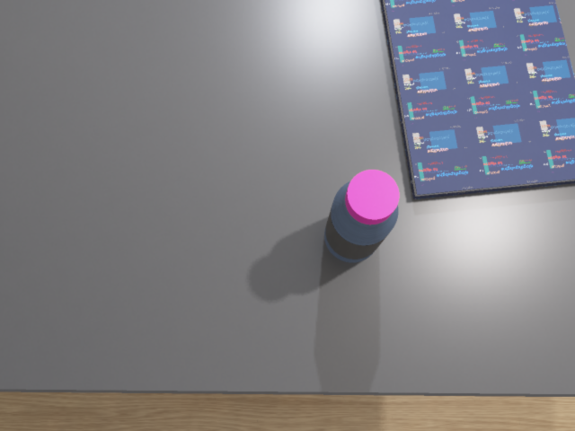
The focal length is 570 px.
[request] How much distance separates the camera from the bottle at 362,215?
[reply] The bottle at 362,215 sits 32.8cm from the camera.
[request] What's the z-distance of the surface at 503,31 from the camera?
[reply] The distance between the lens and the surface at 503,31 is 46.8cm.
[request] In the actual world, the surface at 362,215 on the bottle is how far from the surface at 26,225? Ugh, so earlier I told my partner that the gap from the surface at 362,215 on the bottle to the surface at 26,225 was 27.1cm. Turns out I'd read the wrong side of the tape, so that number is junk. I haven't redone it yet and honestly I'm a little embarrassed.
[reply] Measured in 3D, the distance from the surface at 362,215 on the bottle to the surface at 26,225 is 26.8cm.
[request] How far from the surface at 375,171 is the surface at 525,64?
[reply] A straight line from the surface at 525,64 to the surface at 375,171 would be 21.1cm long.
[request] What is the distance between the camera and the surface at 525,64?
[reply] The distance from the camera to the surface at 525,64 is 46.1cm.
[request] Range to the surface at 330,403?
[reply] The distance between the lens and the surface at 330,403 is 104.4cm.
